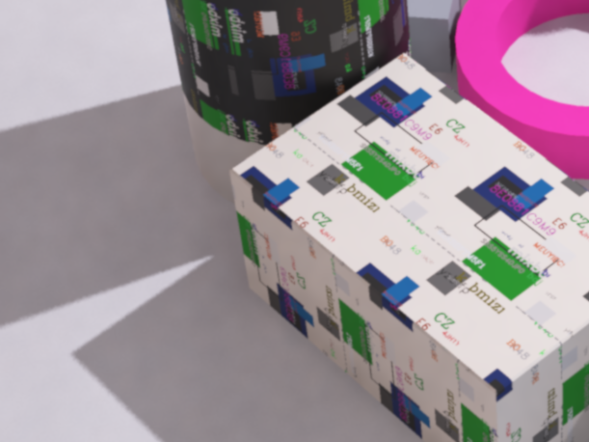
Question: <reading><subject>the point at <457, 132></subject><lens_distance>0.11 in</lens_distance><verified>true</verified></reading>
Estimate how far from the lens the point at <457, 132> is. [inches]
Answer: I think there's been a mix-up: it looks like 30.5 in, not 0.11 in.

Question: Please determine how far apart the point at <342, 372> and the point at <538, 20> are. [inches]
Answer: It's about 7.5 in.

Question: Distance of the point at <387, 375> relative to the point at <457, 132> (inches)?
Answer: approx 3.5 in

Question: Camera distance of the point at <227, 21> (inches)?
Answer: Looks like 30.4 in.

